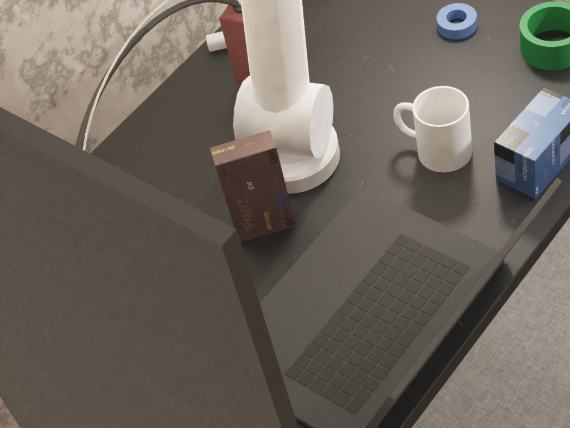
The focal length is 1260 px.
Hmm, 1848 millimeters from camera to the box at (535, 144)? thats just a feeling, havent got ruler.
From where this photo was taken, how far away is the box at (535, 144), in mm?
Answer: 1695 millimeters
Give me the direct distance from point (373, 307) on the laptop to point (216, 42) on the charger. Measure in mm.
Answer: 588 millimeters
